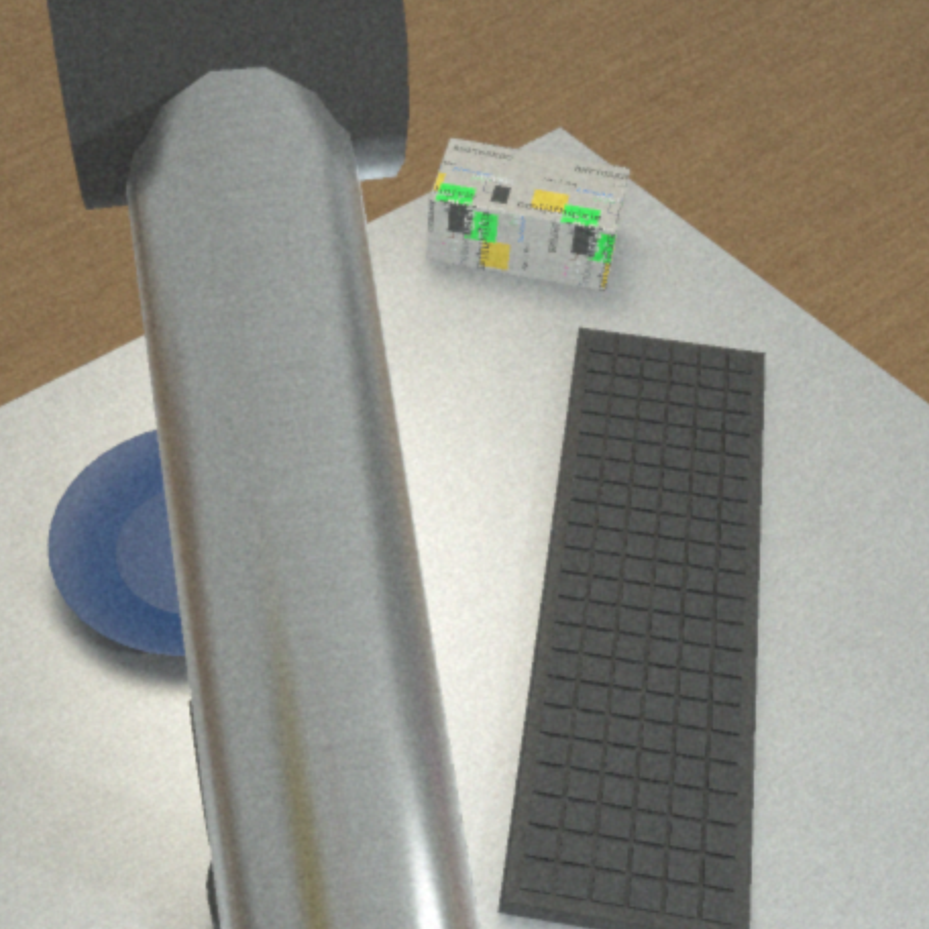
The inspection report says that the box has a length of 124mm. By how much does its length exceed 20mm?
Going by the figure you gave, it's 104mm.
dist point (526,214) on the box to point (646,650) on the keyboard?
Straight line: 315mm.
